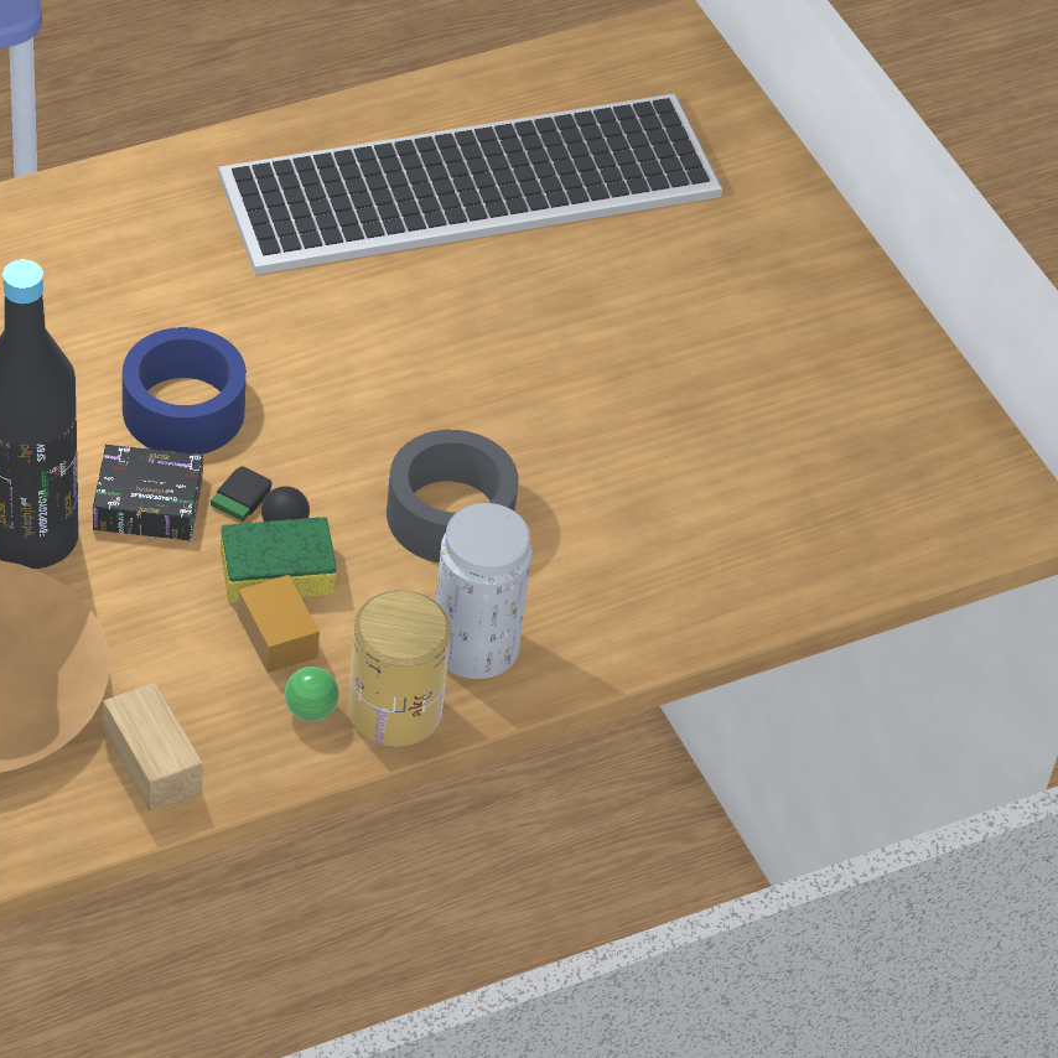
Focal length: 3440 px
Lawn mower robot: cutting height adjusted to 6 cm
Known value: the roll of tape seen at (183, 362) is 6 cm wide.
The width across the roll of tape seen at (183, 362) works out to 6 cm.
